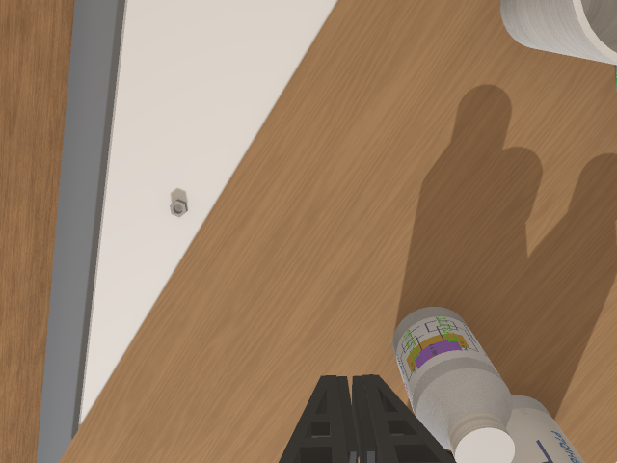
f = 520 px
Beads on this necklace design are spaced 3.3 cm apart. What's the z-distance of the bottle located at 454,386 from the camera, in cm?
27.6 cm or so.
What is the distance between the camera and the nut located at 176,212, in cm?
The camera is 32.8 cm from the nut located at 176,212.
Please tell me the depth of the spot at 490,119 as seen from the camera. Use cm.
Close to 31.6 cm.
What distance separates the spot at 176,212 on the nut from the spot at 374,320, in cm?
Looks like 15.1 cm.
